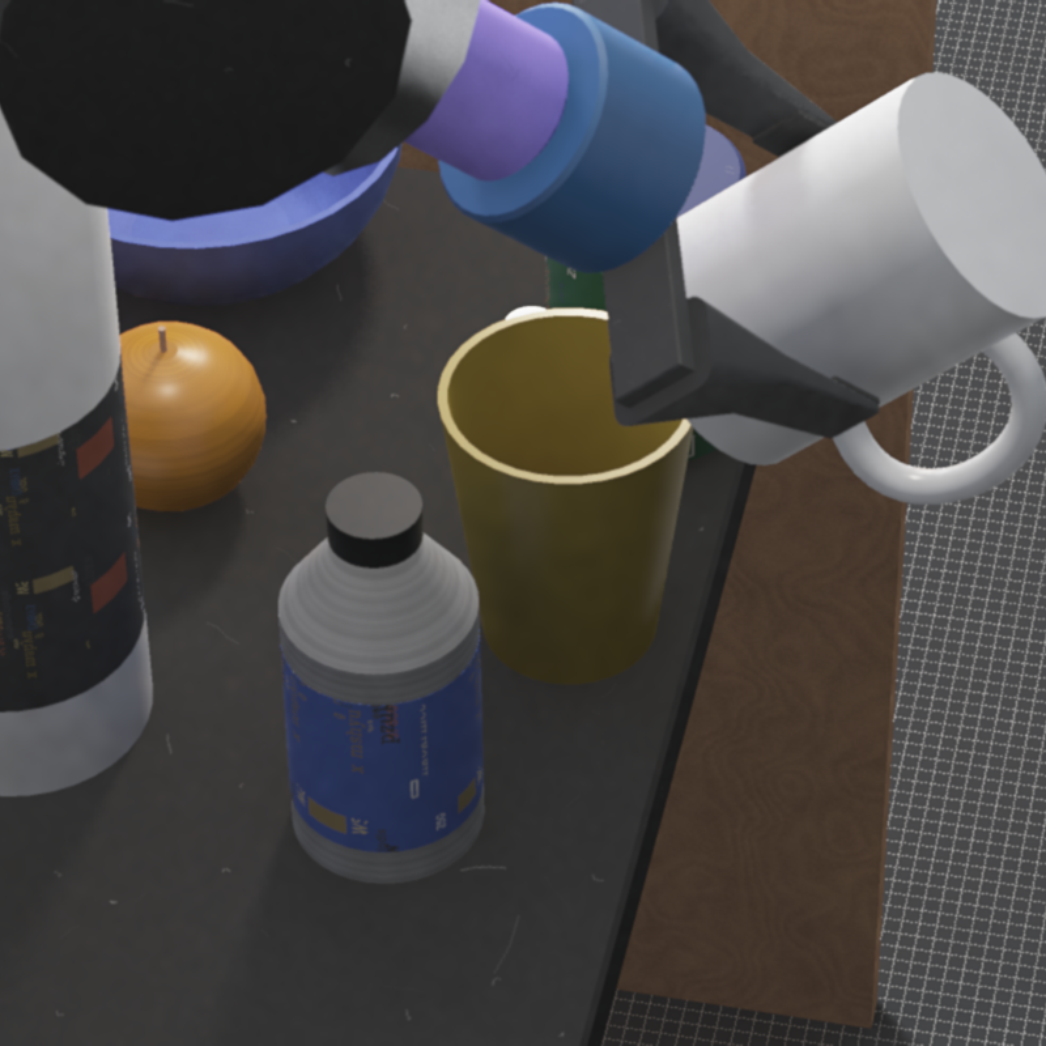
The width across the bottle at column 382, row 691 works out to 0.06 meters.
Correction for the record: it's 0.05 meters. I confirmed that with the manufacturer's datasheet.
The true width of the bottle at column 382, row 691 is 0.05 meters.
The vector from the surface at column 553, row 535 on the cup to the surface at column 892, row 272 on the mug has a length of 0.27 meters.
